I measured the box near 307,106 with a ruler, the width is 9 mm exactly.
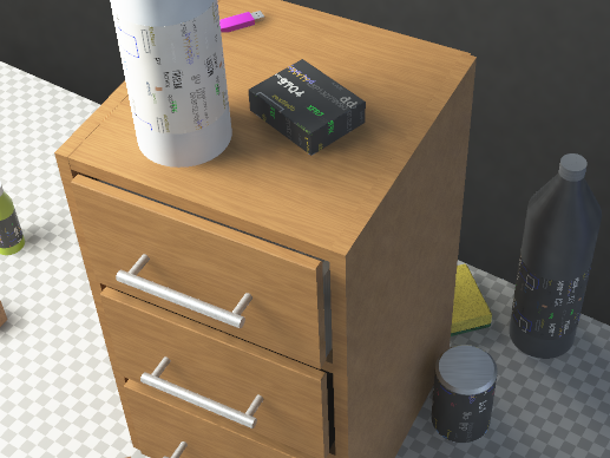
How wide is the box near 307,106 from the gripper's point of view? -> It looks closer to 9 cm, so I'd double-check that 9 mm.
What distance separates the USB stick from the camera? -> 116 cm.
